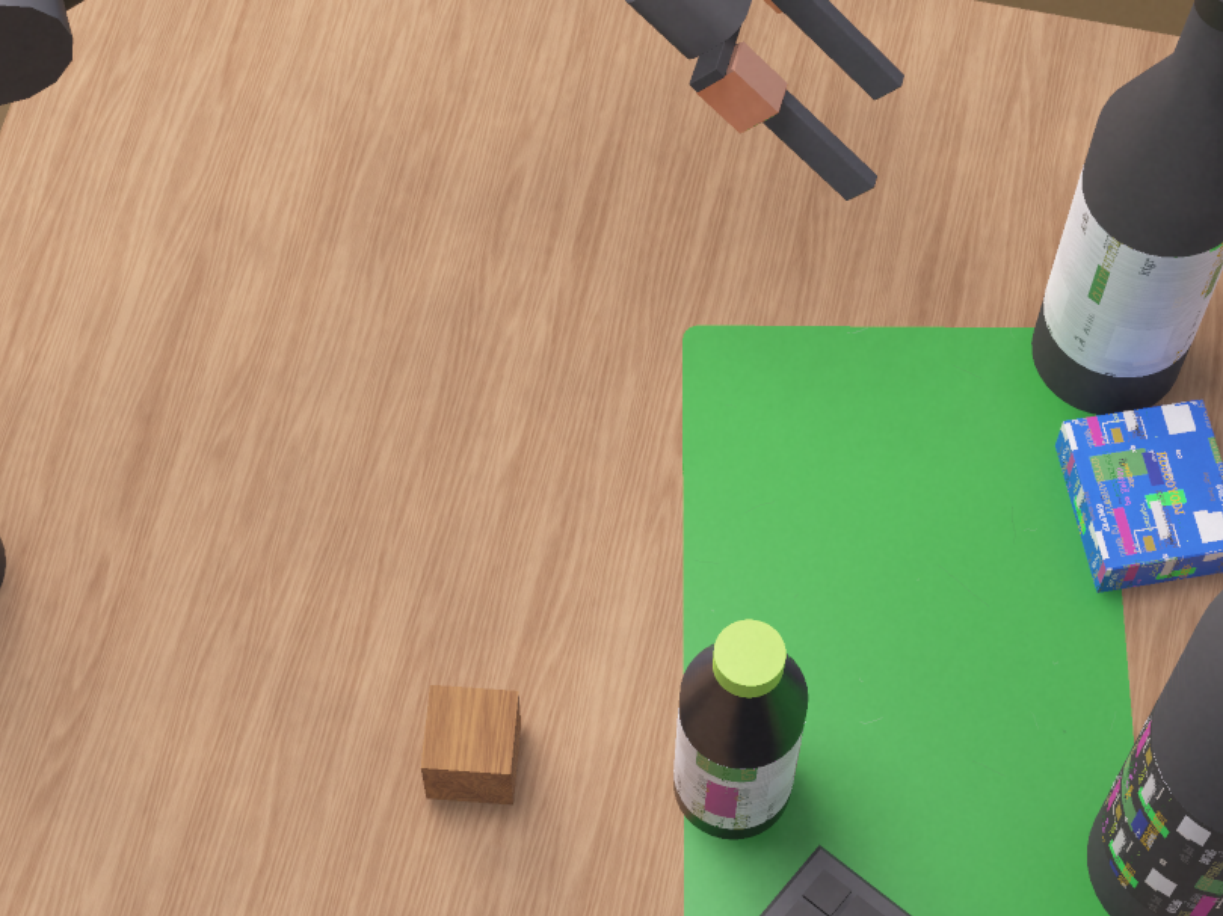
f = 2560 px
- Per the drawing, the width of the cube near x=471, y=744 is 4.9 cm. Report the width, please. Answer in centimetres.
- 4.9 cm
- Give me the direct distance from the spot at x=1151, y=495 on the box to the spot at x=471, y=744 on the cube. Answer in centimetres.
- 40.1 cm
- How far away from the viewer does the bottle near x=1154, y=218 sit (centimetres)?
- 128.2 cm
